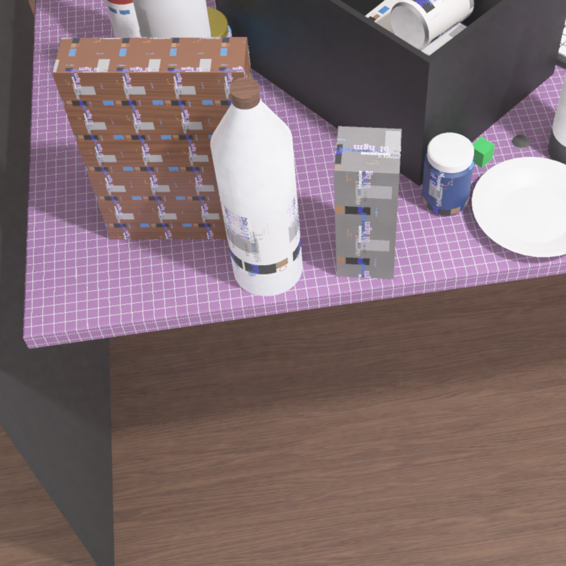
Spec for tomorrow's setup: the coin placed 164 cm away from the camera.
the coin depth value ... 133 cm
